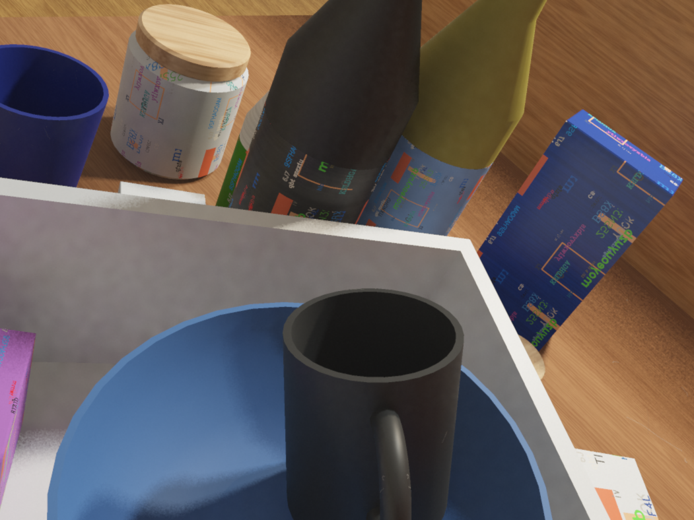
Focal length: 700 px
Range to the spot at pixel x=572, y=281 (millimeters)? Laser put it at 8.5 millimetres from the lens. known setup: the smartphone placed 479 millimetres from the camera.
About 520 millimetres, going by the photo. Is 8.5 millimetres a typo?
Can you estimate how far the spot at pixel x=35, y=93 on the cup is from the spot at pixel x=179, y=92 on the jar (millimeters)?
About 89 millimetres
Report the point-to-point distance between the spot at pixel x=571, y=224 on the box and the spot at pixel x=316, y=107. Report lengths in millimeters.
About 244 millimetres
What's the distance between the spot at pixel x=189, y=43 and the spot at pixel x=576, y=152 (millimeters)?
About 280 millimetres
